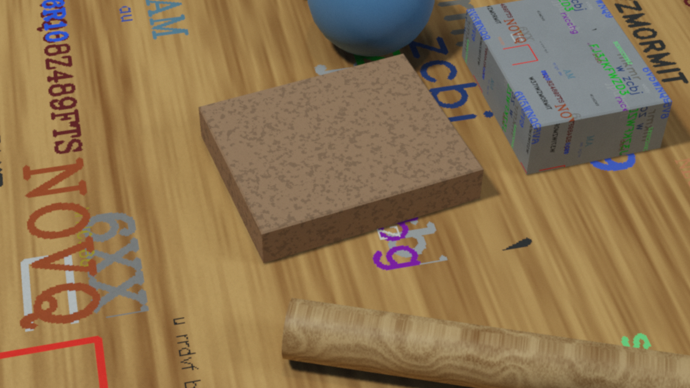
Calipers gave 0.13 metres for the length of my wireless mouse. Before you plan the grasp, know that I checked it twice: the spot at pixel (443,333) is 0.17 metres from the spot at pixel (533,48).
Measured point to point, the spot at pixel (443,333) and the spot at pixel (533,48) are 0.17 metres apart.
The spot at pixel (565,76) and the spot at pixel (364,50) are 0.1 metres apart.
